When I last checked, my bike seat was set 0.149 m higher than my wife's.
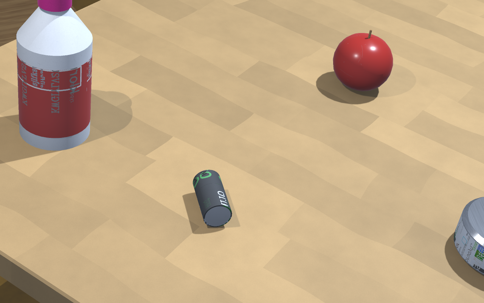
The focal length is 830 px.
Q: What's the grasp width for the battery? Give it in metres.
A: 0.025m
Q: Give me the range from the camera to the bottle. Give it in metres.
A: 0.749m
